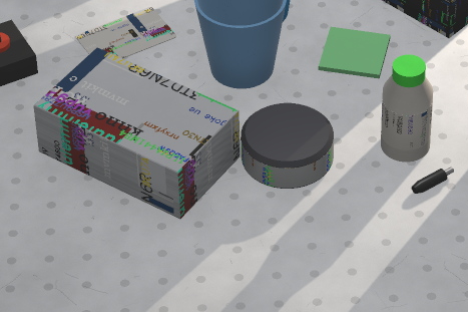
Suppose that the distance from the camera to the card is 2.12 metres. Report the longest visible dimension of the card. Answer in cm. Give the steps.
Depth = 212.0 cm, as given
Edge pixels: (87, 51), (163, 22)
Apparent span = √((163 − 87)² + (51 − 22)²) = 81 px
Focal length ≈ 2050 px
Actual span = depth × apparent span / focal length = 212.0 × 81 / 2050 = 8.4 cm
